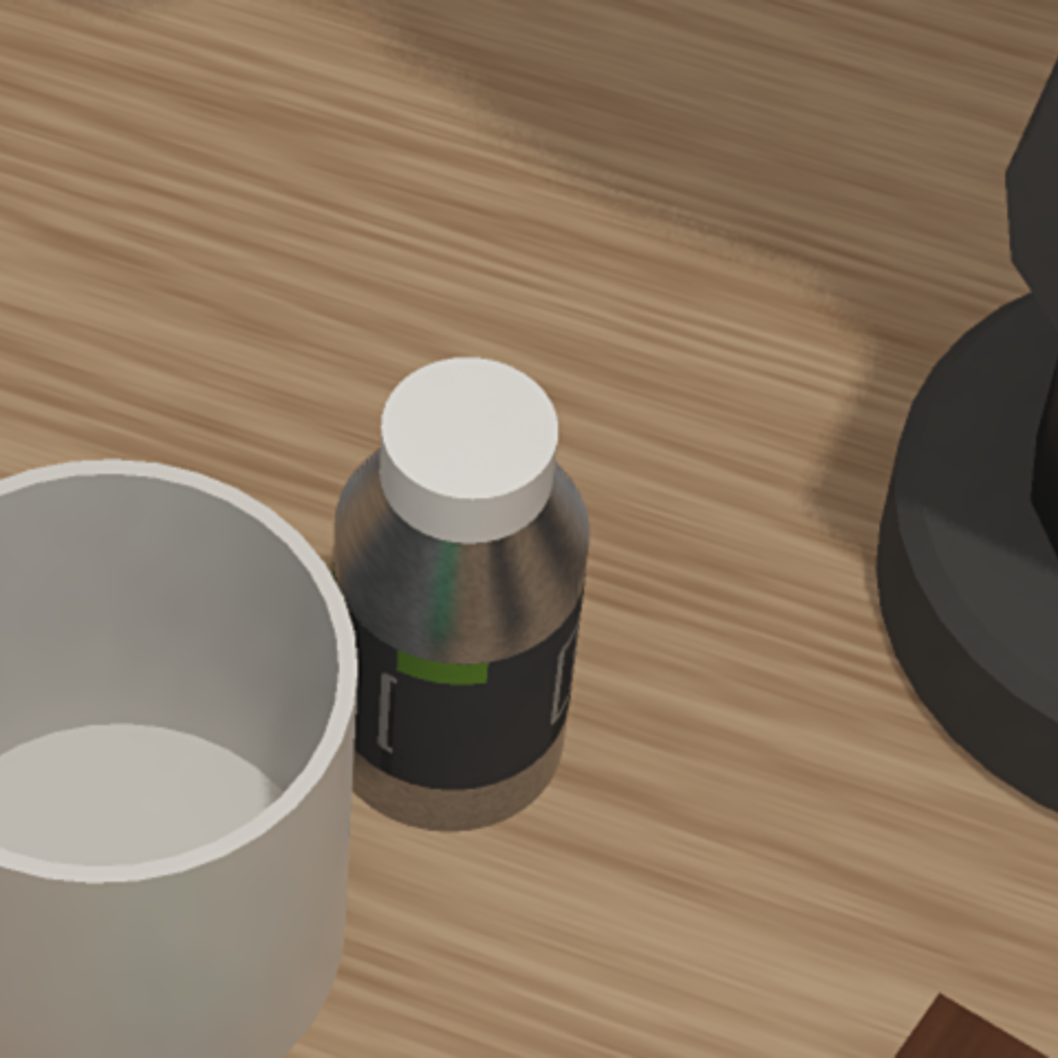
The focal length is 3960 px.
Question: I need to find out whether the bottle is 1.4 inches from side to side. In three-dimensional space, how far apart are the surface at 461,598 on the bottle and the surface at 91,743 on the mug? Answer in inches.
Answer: Roughly 3.8 inches in a straight line.

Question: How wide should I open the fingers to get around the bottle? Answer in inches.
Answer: Maybe 1.7 inches.

